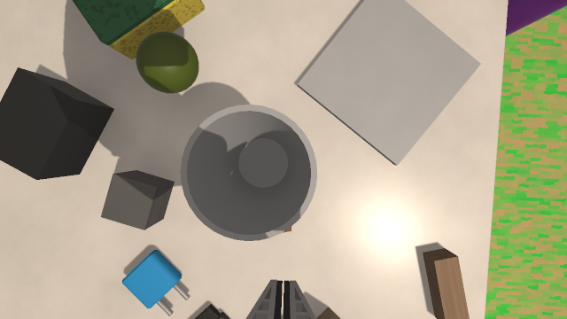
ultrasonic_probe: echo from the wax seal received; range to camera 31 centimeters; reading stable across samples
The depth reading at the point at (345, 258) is 24 centimeters.
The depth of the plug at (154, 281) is 22 centimeters.
